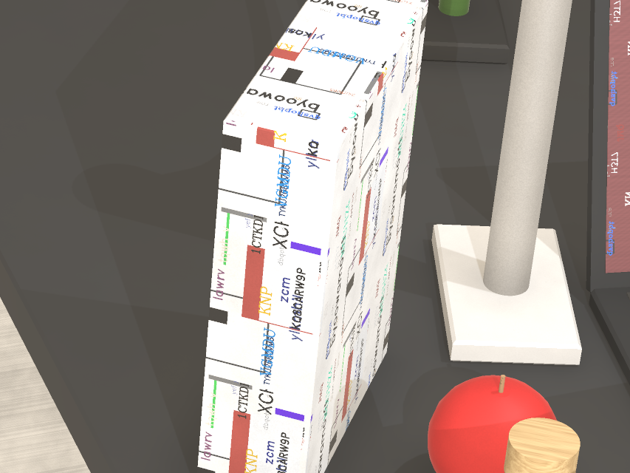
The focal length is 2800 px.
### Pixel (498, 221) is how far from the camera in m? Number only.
1.61

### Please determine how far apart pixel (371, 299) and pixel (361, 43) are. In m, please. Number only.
0.16

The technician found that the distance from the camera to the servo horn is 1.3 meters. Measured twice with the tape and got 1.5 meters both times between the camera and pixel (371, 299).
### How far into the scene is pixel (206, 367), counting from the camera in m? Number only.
1.42

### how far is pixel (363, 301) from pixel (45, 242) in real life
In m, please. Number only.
0.25

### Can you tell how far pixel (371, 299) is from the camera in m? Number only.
1.5

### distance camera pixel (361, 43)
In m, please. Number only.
1.41

